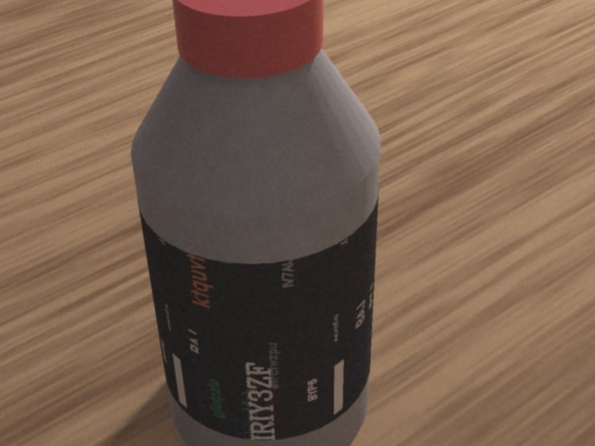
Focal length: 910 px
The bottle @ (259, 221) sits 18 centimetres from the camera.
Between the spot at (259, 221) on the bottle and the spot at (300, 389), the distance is 5 centimetres.
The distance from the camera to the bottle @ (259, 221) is 18 centimetres.
